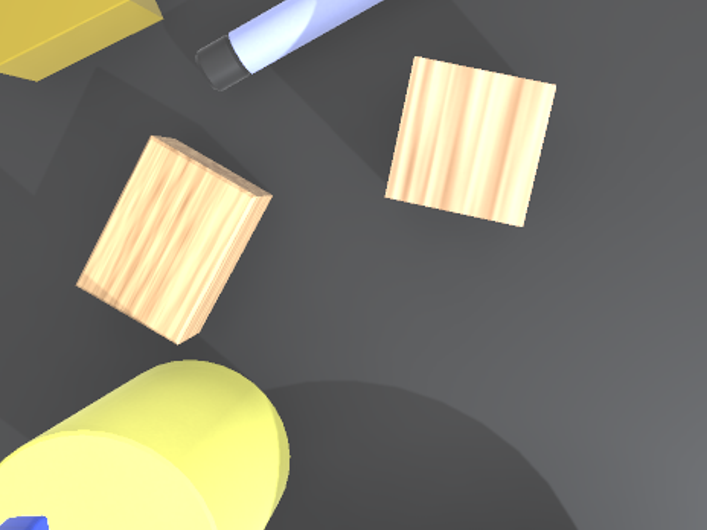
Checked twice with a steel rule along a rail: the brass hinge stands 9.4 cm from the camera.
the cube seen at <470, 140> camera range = 13.4 cm
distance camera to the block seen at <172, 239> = 15.8 cm
